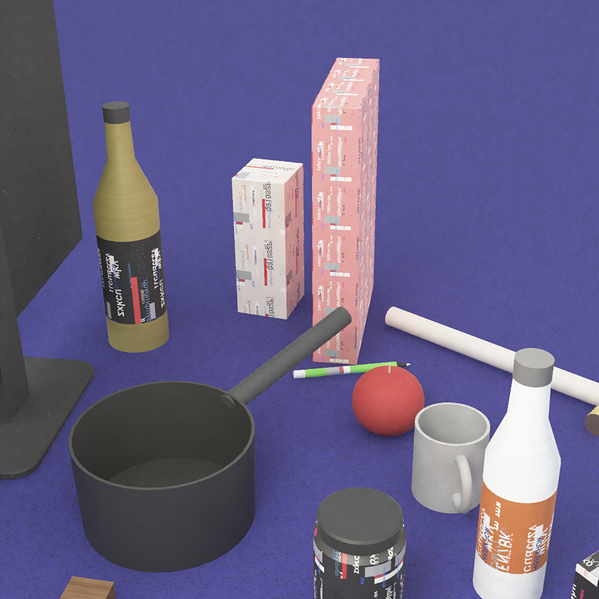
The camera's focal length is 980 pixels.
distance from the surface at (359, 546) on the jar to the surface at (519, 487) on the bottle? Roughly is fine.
~5 inches
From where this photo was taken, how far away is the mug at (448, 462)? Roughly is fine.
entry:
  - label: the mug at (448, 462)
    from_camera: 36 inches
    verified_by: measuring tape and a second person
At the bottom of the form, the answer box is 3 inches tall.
It's 36 inches.
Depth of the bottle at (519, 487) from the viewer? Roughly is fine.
That's 30 inches.
